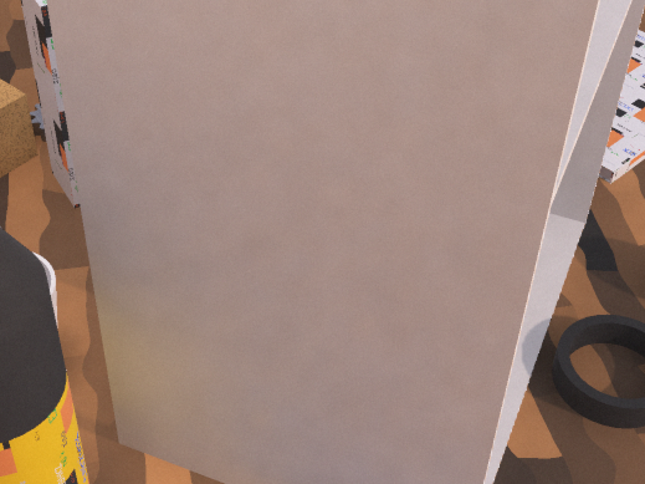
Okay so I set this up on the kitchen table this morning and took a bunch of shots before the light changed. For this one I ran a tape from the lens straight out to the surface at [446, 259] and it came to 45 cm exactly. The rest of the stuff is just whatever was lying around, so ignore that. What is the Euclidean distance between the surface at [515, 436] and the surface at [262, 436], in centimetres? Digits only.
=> 17.2
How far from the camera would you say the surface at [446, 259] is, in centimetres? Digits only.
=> 45
